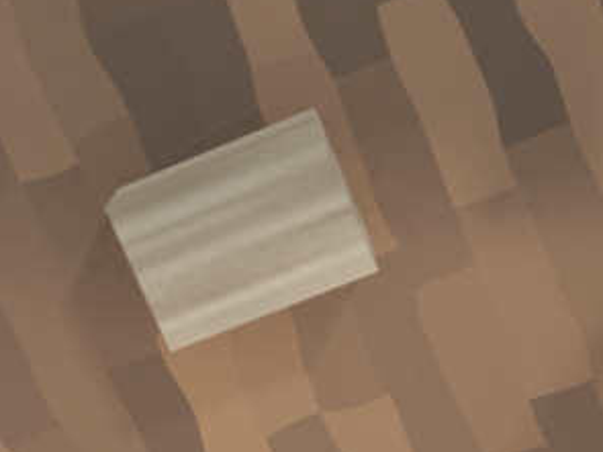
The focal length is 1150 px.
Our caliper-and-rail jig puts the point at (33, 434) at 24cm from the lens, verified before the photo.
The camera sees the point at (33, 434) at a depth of 24cm.
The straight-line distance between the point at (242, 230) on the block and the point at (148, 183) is 2.1cm.
